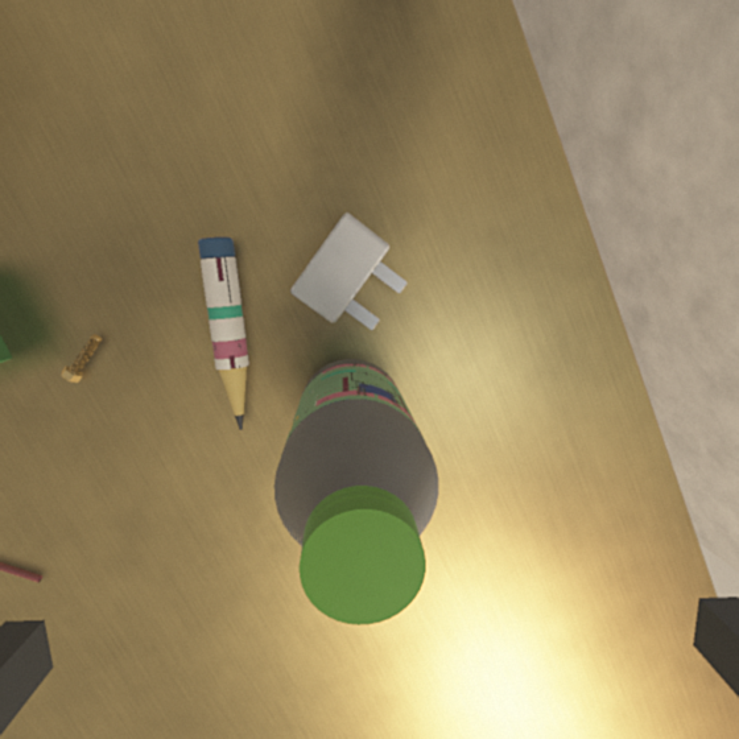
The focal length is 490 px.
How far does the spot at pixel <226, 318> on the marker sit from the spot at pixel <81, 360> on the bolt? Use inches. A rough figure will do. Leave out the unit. 3
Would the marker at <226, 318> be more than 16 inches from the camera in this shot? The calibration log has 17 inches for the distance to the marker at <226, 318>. yep
